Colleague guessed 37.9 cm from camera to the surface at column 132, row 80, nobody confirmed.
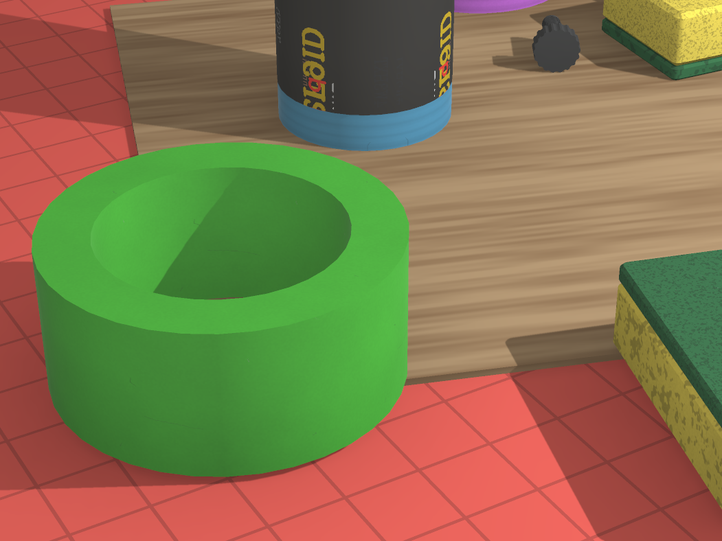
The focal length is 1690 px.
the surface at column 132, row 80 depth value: 68.9 cm
